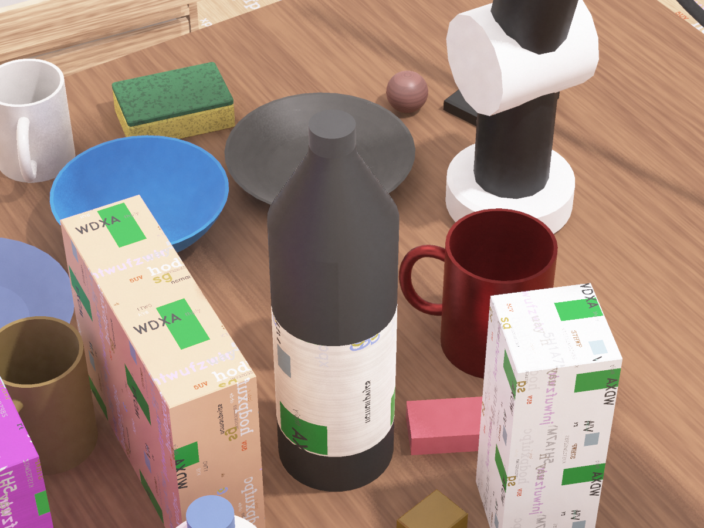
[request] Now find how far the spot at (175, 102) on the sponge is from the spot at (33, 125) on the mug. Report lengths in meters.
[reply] ~0.141m
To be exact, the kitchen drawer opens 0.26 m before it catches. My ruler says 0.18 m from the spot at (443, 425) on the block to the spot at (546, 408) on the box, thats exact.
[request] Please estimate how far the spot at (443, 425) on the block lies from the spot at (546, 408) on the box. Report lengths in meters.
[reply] I get 0.18m.
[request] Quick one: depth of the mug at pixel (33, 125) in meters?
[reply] 1.409m.
